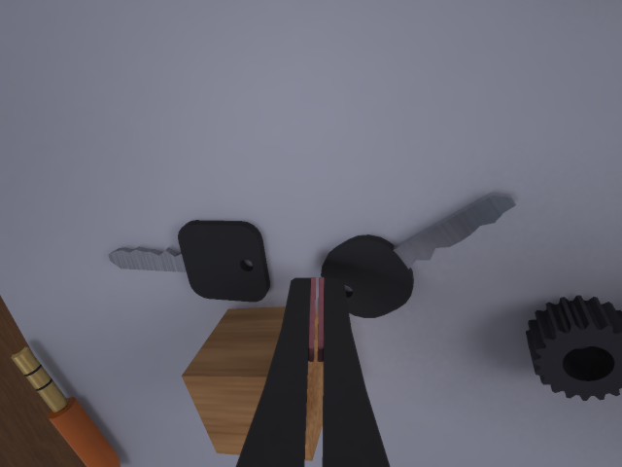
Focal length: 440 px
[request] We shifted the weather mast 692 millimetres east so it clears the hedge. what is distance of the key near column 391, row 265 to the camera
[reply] 114 millimetres
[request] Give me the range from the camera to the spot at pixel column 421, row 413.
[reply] 139 millimetres
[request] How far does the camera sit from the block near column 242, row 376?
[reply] 110 millimetres
